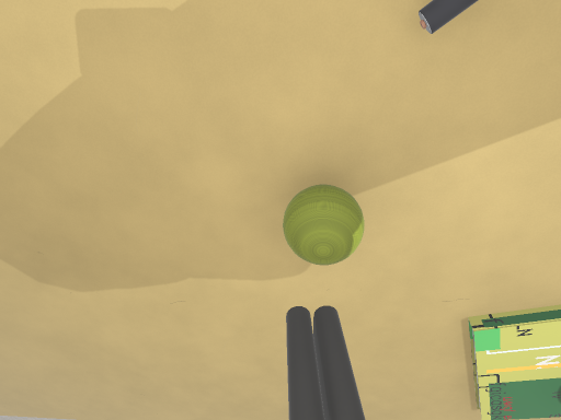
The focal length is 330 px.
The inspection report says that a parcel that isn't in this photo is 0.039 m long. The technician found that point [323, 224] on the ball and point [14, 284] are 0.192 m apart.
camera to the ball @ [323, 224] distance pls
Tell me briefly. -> The scene depth at the ball @ [323, 224] is 0.109 m.
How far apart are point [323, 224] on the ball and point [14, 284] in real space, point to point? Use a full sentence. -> Between point [323, 224] on the ball and point [14, 284], the distance is 0.192 m.
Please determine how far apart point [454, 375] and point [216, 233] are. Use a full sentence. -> In the real scene, point [454, 375] and point [216, 233] are separated by 0.169 m, point to point.
